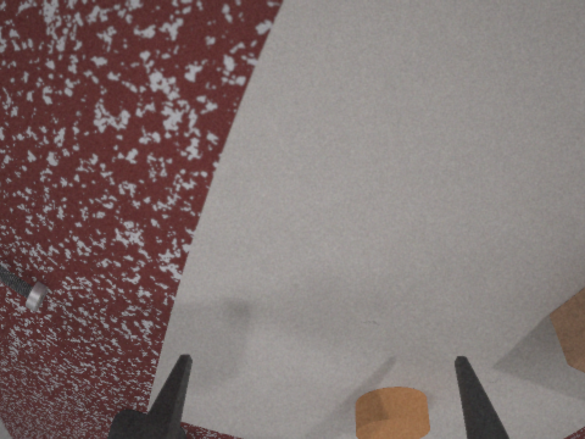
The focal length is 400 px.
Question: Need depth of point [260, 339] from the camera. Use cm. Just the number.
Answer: 14

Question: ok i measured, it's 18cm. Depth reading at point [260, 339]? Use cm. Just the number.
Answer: 18

